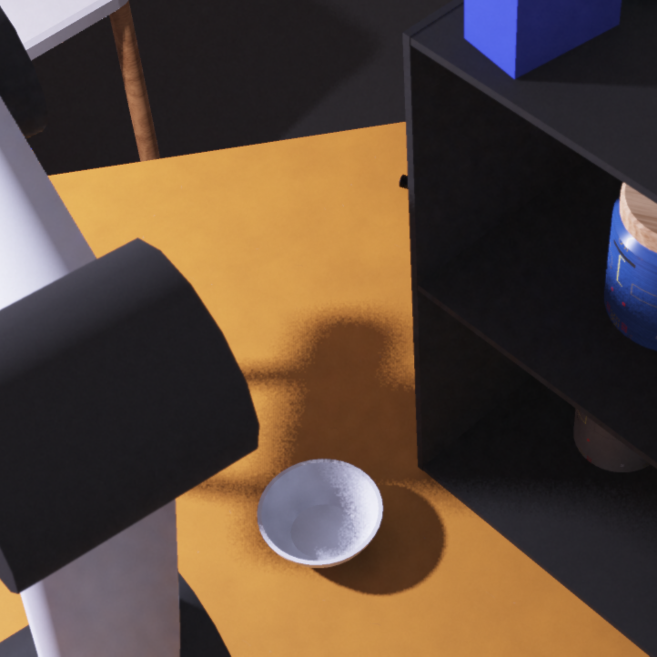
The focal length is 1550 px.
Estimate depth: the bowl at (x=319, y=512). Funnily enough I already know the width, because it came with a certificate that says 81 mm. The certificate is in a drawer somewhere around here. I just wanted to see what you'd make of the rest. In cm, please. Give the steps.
True size: about 8.1 cm, as given
Edge pixels: (278, 554), (362, 470)
Apparent size = sqrt((362 - 278)^2 + (554 - 470)^2) = 119 px
Distance = focal length * true size / apparent size = 1550 * 8.1 / 119 = 105.5 cm
